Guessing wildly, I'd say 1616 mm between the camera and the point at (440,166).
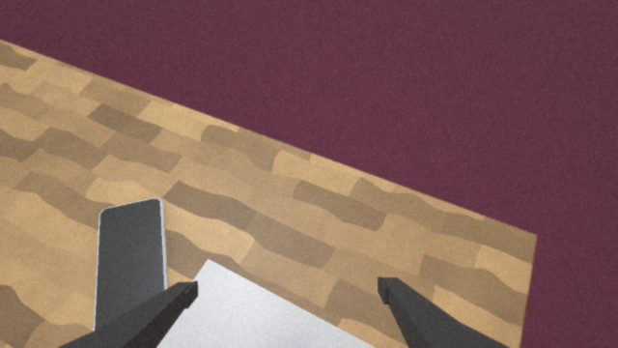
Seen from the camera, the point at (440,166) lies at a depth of 1331 mm.
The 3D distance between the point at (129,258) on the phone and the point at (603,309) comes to 1204 mm.
